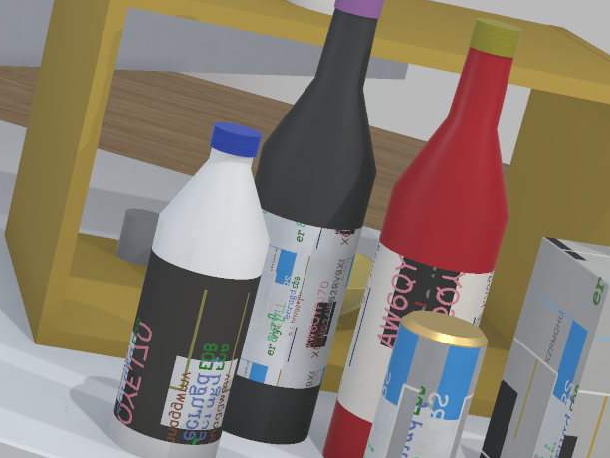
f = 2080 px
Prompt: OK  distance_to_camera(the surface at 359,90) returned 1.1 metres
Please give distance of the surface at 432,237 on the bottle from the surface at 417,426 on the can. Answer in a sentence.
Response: Taking depth into account, the surface at 432,237 on the bottle and the surface at 417,426 on the can are 0.11 metres apart.

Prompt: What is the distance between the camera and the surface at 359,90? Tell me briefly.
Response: The depth at the surface at 359,90 is 1.1 metres.

